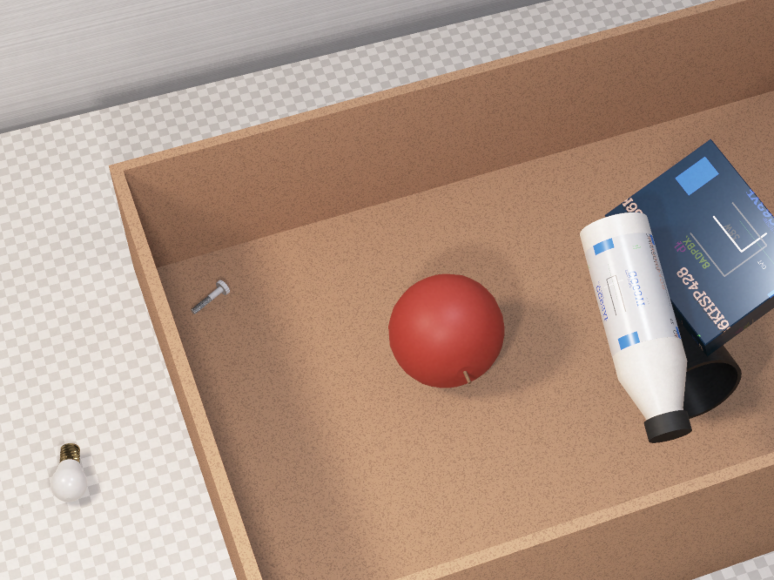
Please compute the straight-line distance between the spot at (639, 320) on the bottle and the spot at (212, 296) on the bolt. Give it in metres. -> The distance is about 0.36 m.
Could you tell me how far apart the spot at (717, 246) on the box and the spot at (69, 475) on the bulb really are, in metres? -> They're about 0.48 m apart.
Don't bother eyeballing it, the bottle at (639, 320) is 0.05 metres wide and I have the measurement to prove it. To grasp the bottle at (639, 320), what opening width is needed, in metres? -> 0.05 m
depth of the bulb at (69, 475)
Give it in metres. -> Depth: 1.43 m.
